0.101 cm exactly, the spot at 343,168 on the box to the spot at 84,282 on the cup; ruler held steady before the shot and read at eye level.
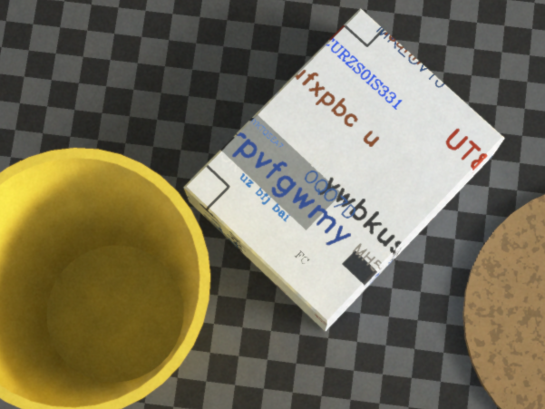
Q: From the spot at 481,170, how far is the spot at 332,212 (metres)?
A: 0.066 m
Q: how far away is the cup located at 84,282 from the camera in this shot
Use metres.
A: 0.461 m
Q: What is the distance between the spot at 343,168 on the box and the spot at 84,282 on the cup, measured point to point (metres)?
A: It looks closer to 0.101 m, so I'd double-check that 0.101 cm.
